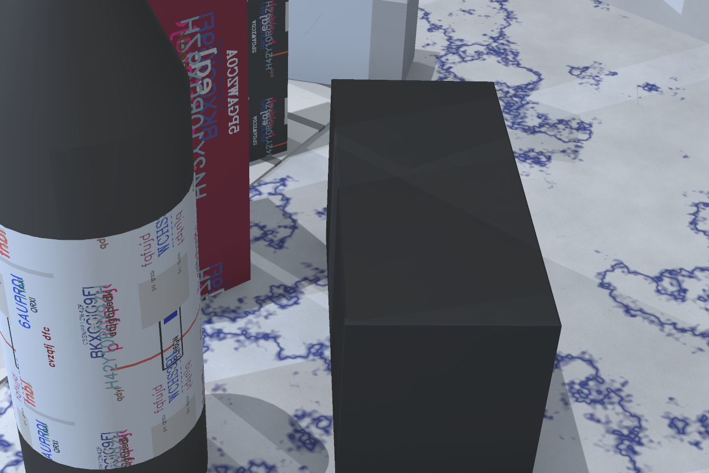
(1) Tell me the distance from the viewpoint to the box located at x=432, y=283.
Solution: 45 centimetres.
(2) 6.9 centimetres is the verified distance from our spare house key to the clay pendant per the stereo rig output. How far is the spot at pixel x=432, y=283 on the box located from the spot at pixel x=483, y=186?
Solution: 7.3 centimetres.
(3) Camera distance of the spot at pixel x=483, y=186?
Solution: 50.5 centimetres.
